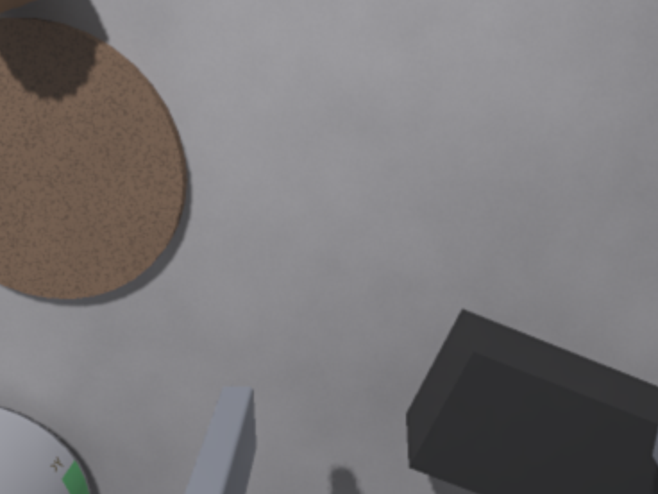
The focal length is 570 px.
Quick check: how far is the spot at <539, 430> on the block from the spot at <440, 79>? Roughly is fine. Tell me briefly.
Roughly 10 cm in a straight line.
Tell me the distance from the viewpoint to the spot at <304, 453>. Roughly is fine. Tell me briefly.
It's roughly 21 cm from the lens.
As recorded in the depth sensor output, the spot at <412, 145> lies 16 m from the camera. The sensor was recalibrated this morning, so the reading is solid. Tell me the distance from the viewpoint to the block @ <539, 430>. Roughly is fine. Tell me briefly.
Somewhere near 17 cm.
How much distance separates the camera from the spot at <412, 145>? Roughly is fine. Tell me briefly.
16 m can't be right. It looks like about 16 cm.
